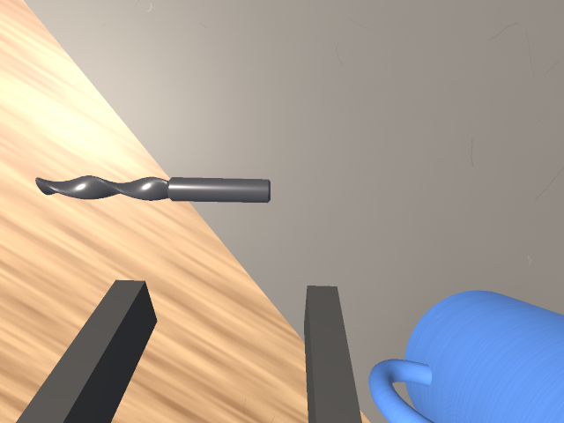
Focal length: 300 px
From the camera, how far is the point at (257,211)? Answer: 0.168 metres
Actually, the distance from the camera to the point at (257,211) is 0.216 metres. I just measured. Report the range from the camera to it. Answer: 0.216 metres
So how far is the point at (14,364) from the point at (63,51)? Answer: 0.222 metres
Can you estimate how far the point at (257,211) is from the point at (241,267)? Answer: 0.043 metres
